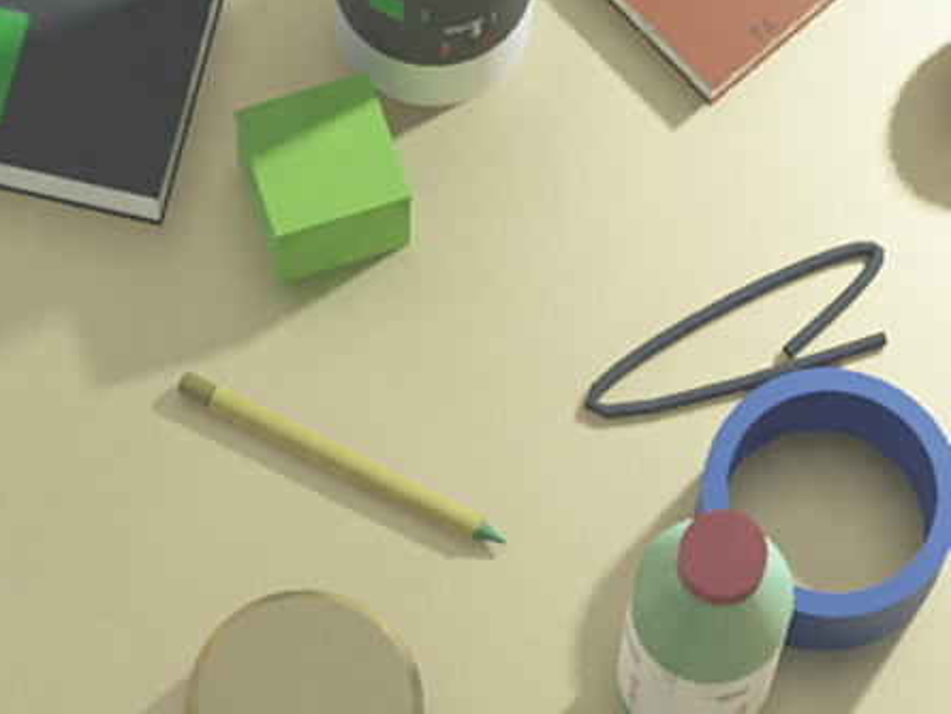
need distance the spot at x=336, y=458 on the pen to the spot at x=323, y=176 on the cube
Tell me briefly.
Looks like 0.1 m.
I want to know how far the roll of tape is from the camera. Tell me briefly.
Somewhere near 1.77 m.
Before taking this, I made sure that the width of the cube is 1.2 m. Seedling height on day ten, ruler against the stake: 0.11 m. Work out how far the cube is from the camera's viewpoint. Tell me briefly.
1.78 m or so.
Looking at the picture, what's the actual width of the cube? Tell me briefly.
1.2 m can't be right. It looks like about 0.06 m.
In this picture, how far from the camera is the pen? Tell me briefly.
Maybe 1.78 m.
